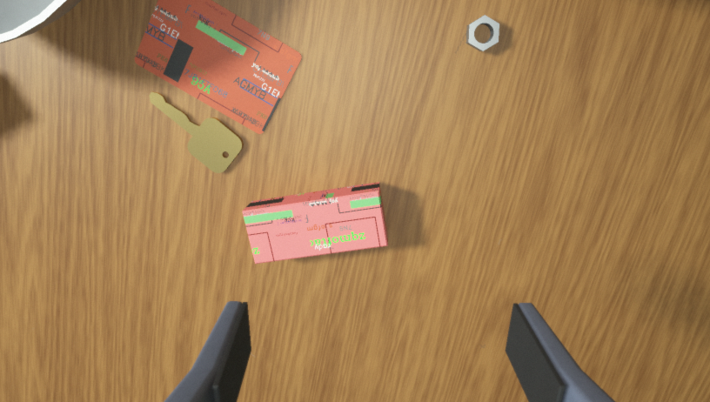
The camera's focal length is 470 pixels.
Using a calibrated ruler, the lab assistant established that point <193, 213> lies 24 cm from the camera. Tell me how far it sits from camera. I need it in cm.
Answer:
24 cm
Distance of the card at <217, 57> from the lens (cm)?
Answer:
22 cm
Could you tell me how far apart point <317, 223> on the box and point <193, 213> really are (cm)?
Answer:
7 cm
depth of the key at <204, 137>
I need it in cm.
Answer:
23 cm
